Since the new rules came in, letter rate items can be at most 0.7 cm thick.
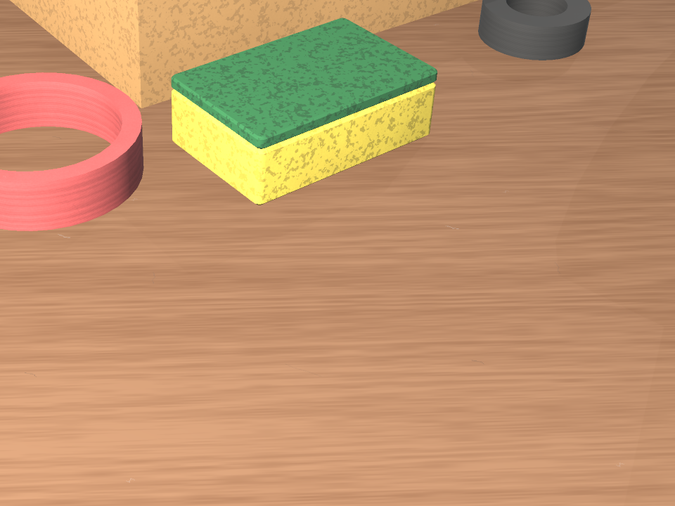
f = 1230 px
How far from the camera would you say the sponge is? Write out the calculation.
True span ~ 11.8 cm
Edges: (185, 150), (432, 66)
Span in pixels = sqrt((432 - 185)**2 + (150 - 66)**2) = 261 px
Depth = focal length * true span / span in pixels = 1230 * 11.8 / 261 = 55.6 cm
